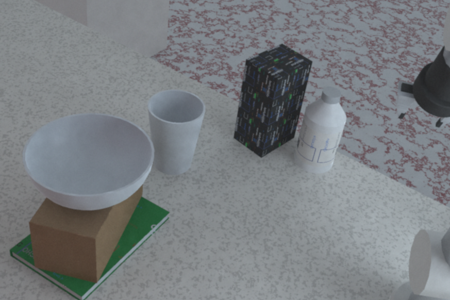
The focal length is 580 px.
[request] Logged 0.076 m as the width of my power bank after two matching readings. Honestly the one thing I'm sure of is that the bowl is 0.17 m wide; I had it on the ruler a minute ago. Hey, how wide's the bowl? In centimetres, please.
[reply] 17 cm
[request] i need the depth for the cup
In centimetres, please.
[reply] 97.2 cm
